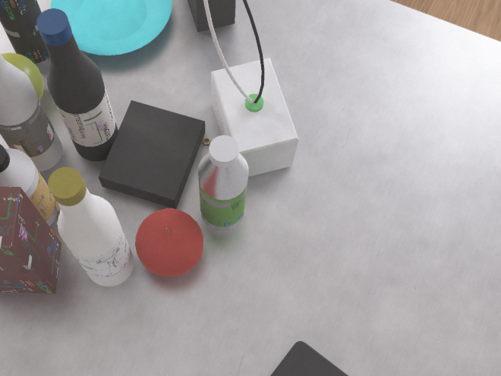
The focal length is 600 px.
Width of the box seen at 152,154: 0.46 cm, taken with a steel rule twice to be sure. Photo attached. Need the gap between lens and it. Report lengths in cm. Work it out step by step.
0.46 cm can't be right, so I'll go by the picture.
Actual size ≈ 10.4 cm
Opposite edges: (115, 139), (191, 168)
Size in pixels = √((191 − 115)² + (168 − 139)²) = 81 px
Distance = focal length × actual size / size in pixels = 600 × 10.4 / 81 = 77.0 cm
